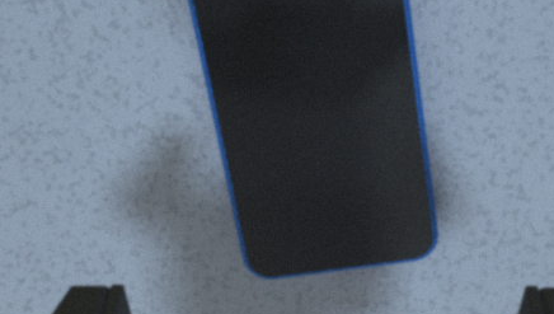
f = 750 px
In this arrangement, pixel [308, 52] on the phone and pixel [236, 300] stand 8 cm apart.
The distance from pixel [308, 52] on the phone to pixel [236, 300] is 8 cm.
